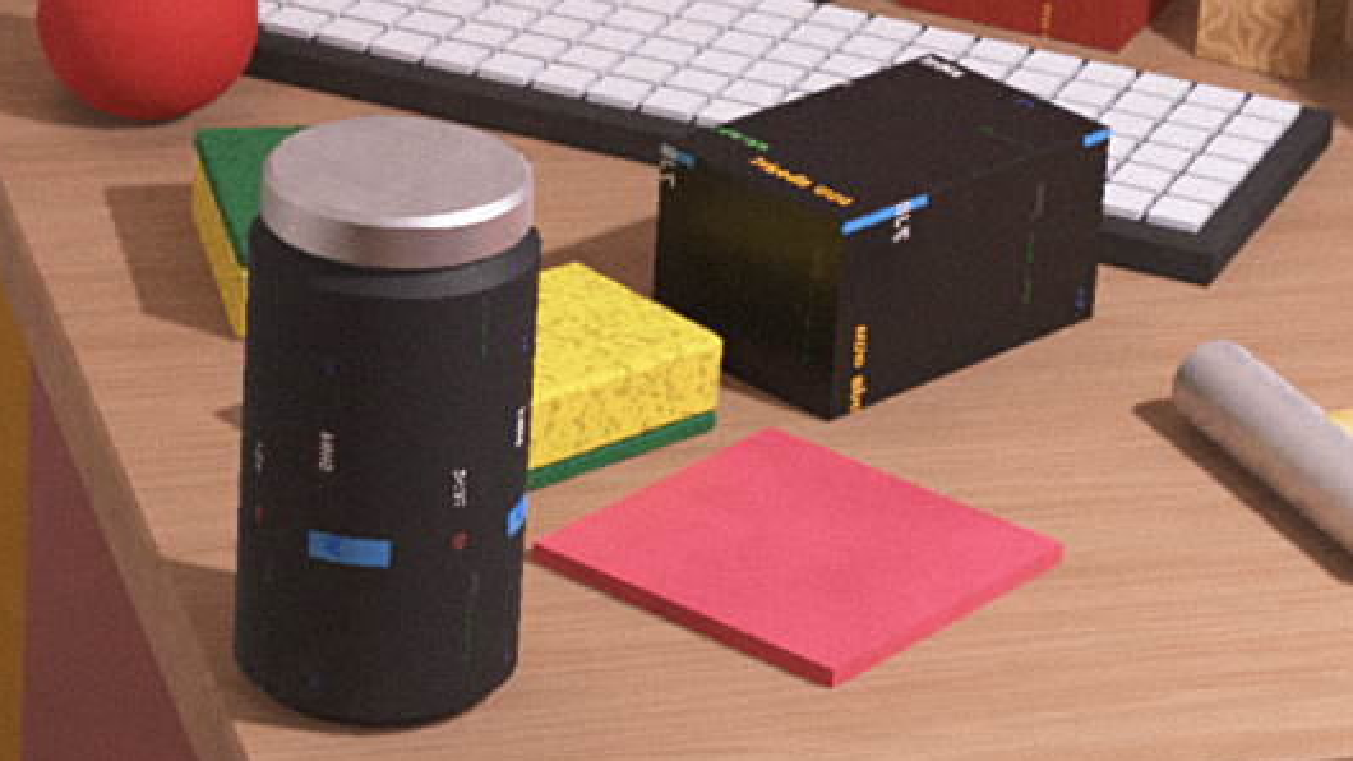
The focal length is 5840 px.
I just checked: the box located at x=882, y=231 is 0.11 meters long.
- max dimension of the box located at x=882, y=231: 0.11 meters
